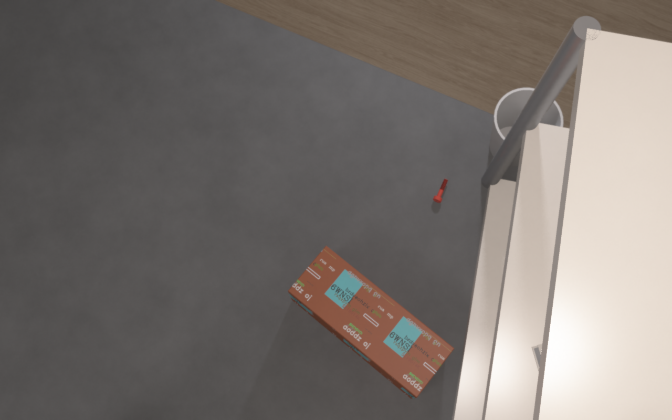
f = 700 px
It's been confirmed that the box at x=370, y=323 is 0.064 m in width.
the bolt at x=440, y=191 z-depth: 0.789 m
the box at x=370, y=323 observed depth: 0.695 m
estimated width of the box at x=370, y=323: 0.064 m
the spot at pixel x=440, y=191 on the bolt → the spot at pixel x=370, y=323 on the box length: 0.183 m
